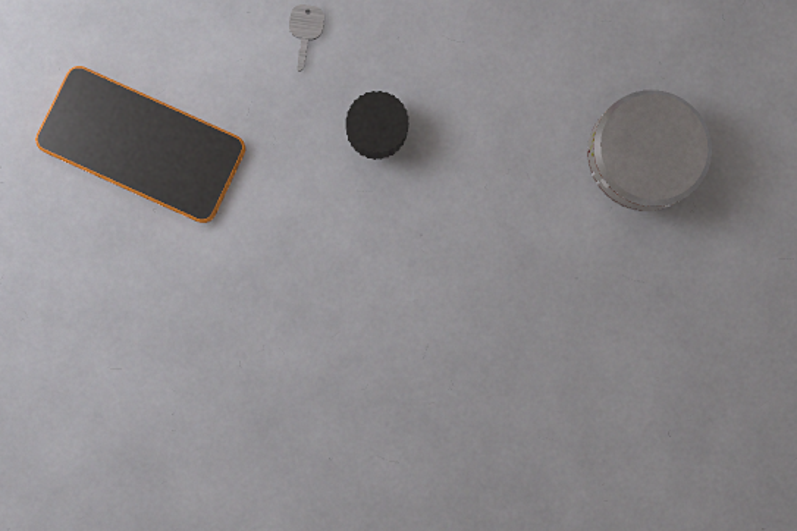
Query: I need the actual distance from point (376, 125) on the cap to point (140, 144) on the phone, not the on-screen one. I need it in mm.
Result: 175
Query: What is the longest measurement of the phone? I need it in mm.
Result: 145
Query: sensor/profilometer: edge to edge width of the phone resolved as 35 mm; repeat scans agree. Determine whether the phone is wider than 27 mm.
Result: yep
